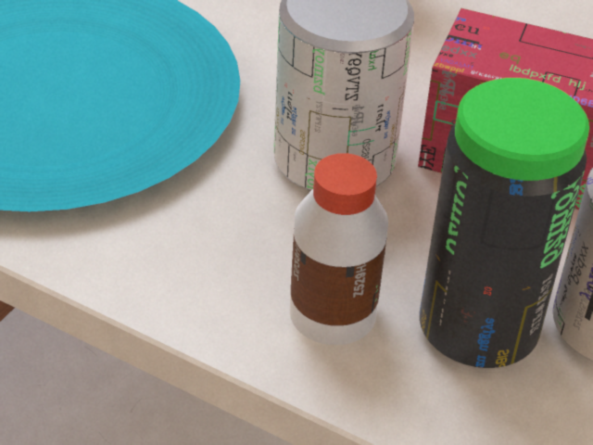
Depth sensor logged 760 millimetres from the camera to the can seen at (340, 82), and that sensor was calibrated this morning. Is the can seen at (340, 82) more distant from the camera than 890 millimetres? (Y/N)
N
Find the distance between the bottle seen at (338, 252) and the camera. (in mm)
682 millimetres
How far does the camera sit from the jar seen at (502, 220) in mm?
638 millimetres
